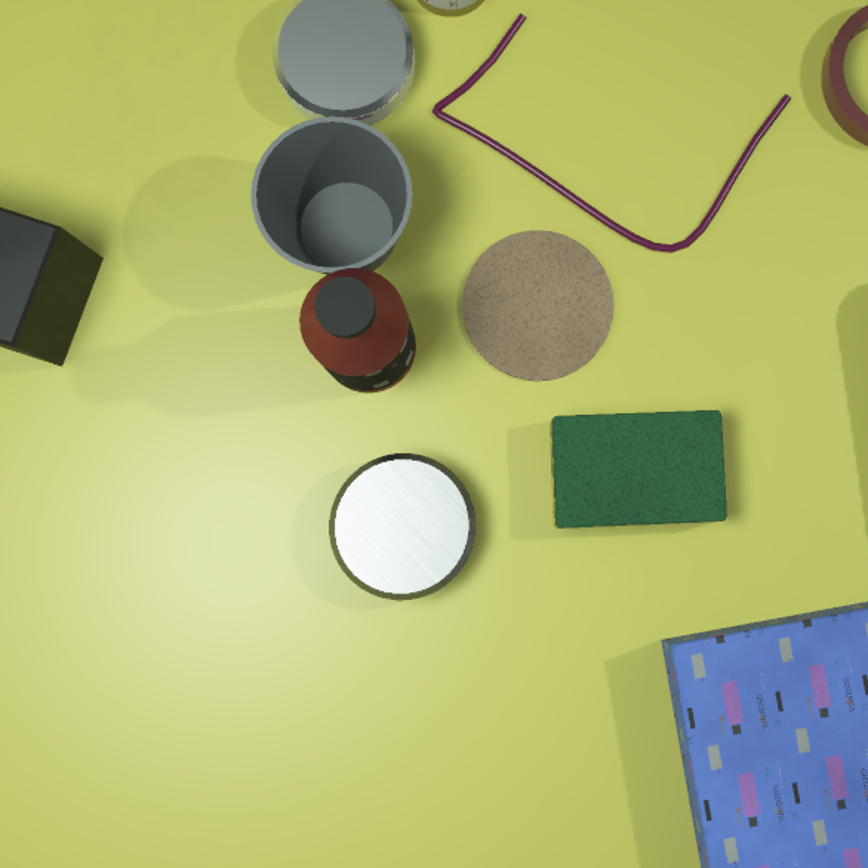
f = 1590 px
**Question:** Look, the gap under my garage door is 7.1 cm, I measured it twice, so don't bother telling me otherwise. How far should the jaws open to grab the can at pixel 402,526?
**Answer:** around 8.4 cm

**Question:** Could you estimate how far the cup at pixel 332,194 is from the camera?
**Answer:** around 98 cm

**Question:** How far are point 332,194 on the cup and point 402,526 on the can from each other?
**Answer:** around 21 cm

